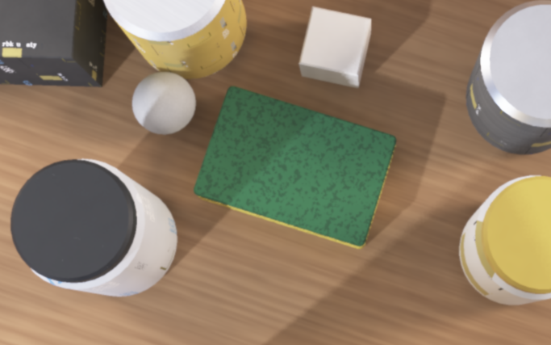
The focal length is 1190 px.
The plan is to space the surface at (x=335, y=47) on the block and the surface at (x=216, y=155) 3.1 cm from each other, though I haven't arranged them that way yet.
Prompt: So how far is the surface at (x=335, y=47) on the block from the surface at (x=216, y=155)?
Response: Straight line: 10 cm.

